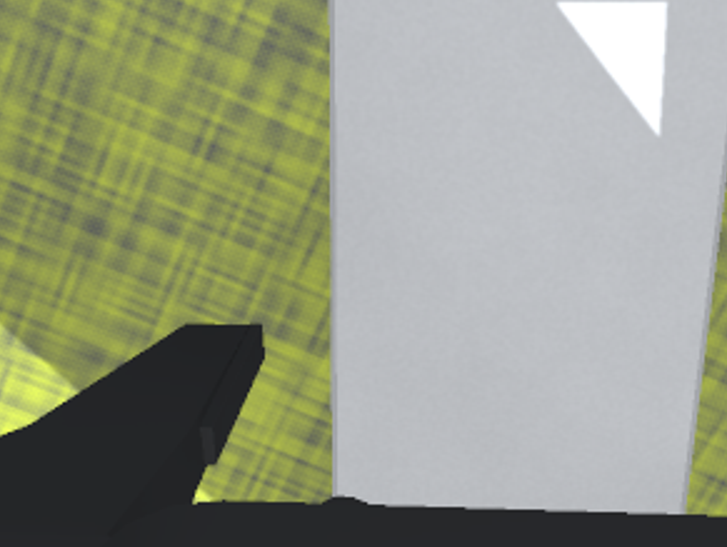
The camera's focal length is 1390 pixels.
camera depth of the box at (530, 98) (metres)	0.159
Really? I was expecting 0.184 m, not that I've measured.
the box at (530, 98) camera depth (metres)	0.159
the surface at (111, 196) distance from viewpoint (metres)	0.231
